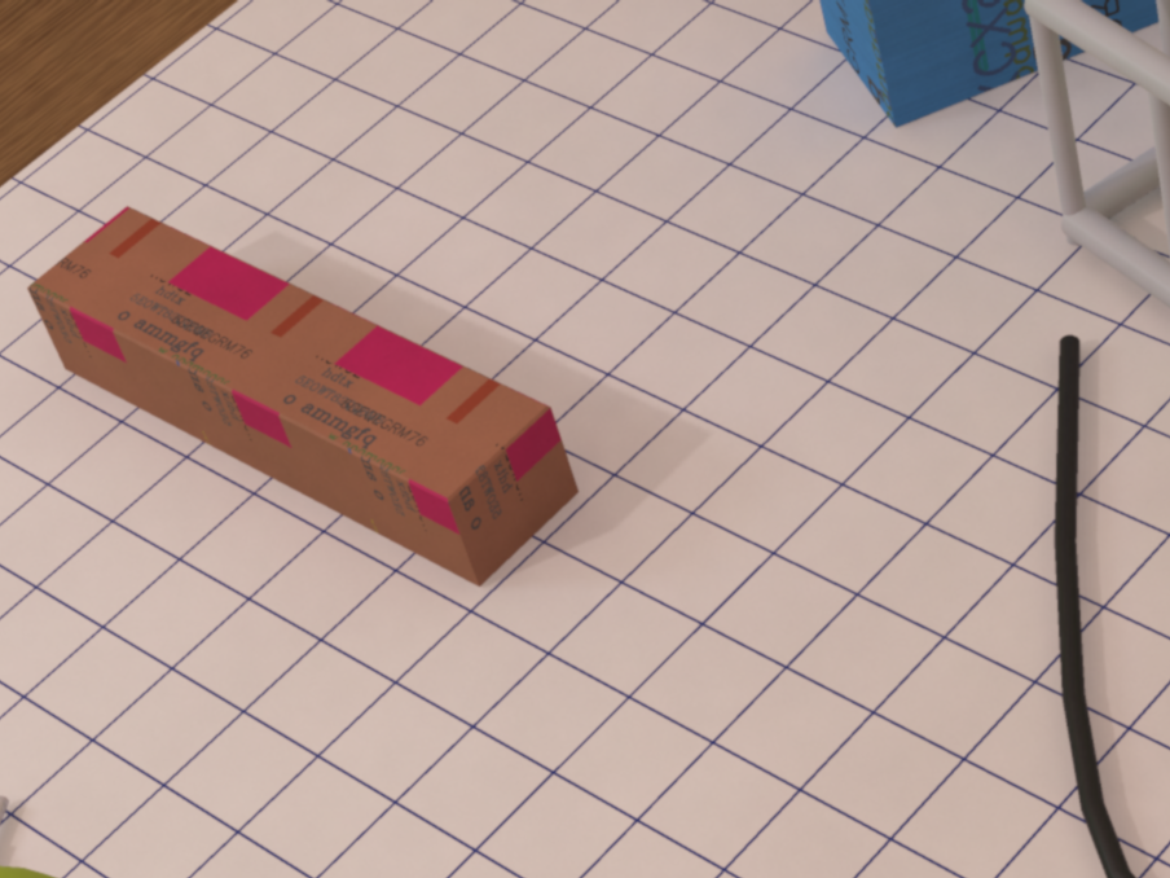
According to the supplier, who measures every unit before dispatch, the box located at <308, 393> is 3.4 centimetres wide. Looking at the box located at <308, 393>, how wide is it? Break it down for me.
Real size ≈ 3.4 cm, as given
There's nothing to calculate: the width is 3.4 cm.
